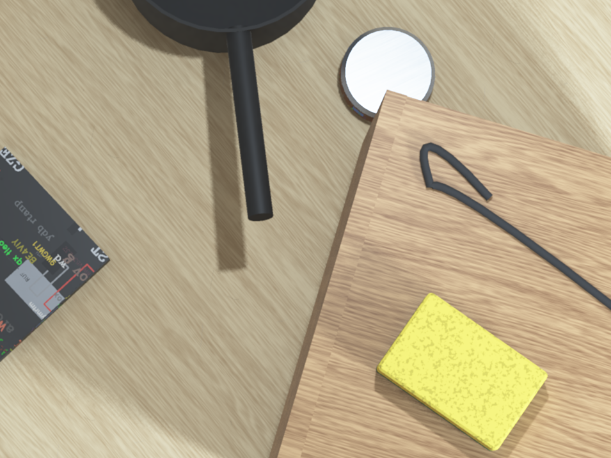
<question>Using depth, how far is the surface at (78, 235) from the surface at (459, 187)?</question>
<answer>0.41 m.</answer>
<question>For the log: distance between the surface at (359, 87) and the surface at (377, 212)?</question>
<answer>0.29 m.</answer>
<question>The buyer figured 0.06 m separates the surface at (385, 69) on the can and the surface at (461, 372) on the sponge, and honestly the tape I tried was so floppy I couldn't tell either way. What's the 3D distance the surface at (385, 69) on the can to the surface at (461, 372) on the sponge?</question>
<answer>0.41 m.</answer>
